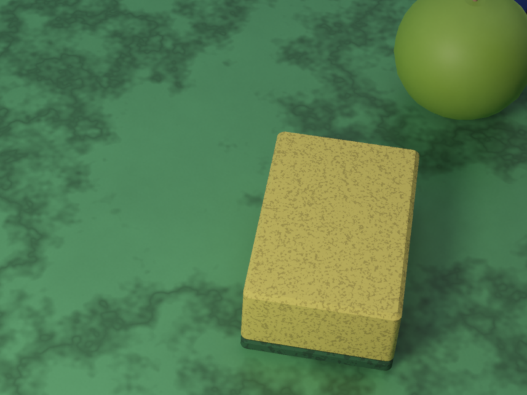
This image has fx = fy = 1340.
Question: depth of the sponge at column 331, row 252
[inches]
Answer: 22.7

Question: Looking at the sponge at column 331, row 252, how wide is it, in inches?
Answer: 2.6

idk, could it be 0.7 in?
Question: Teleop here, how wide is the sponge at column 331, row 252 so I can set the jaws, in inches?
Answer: 2.6

